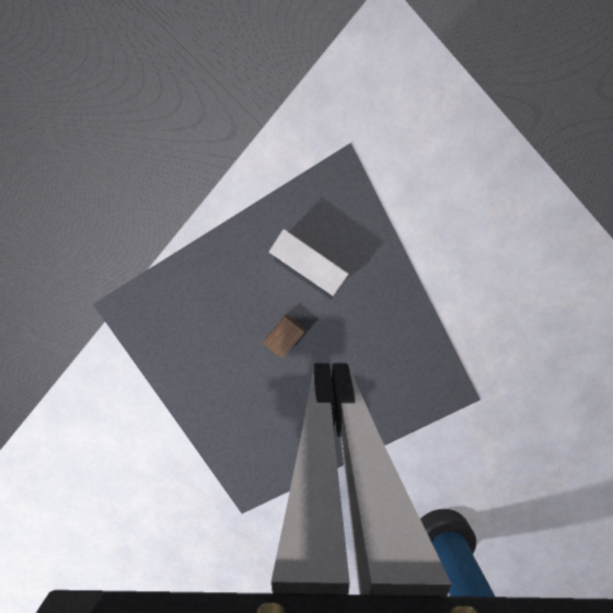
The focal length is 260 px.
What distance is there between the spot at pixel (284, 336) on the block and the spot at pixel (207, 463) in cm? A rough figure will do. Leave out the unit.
26
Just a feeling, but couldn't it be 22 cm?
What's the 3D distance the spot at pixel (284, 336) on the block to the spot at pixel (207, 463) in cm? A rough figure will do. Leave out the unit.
26
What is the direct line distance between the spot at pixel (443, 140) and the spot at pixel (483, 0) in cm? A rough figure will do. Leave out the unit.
136
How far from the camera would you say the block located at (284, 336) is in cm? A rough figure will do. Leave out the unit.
36
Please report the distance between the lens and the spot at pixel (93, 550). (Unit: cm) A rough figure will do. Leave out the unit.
46
